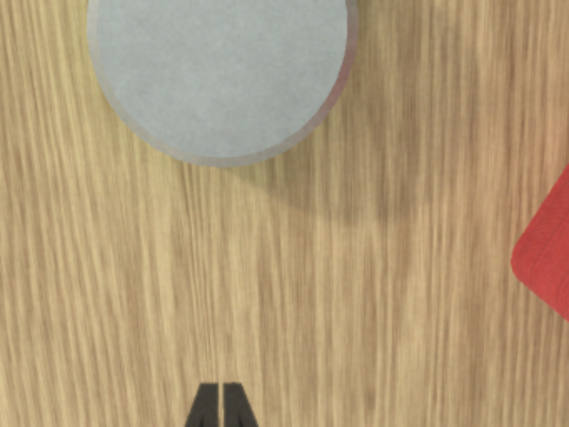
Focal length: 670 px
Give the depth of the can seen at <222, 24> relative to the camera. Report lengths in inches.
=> About 8.2 inches
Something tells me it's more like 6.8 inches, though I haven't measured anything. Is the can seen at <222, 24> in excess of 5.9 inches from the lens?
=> Yes
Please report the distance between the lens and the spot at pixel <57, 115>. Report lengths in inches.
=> About 9.6 inches
